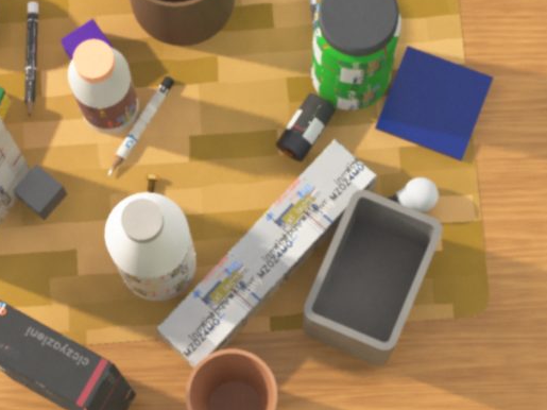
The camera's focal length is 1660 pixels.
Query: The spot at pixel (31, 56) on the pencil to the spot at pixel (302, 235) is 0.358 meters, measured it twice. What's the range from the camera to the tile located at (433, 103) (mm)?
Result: Approx. 1772 millimeters
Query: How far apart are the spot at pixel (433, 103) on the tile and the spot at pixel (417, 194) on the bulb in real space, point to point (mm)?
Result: Approx. 113 millimeters
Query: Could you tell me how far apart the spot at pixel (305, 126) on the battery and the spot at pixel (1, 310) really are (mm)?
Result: Approx. 413 millimeters
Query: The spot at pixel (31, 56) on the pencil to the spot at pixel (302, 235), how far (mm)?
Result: 358 millimeters
